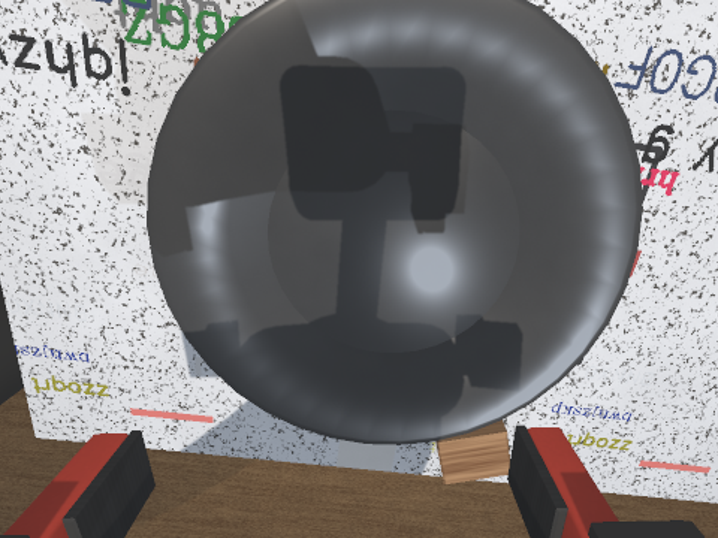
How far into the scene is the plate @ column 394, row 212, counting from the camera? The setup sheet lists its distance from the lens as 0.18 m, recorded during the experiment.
0.18 m
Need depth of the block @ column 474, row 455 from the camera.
approximately 0.207 m
